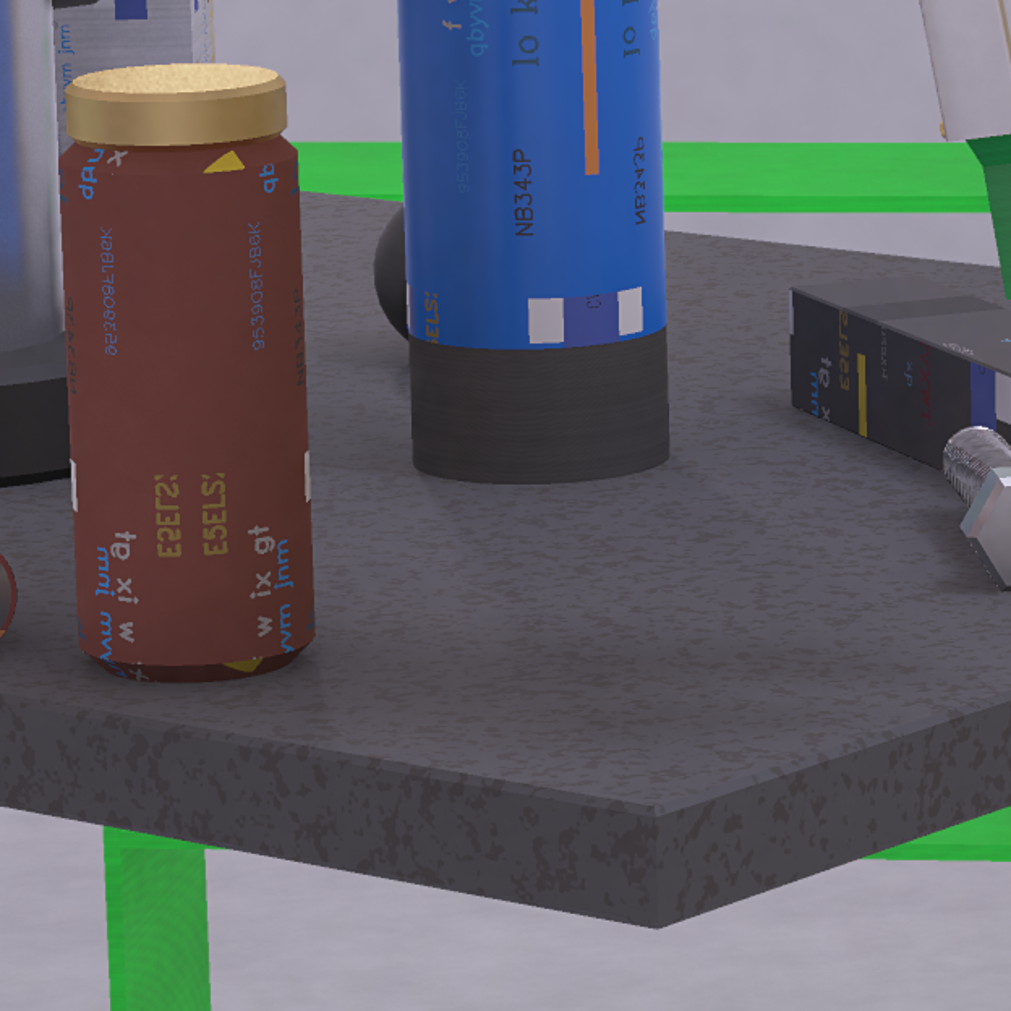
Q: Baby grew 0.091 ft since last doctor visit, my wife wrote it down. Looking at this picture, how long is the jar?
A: The longest visible dimension of the jar is 0.5 ft.
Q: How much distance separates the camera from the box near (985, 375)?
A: The box near (985, 375) sits 6.4 ft from the camera.
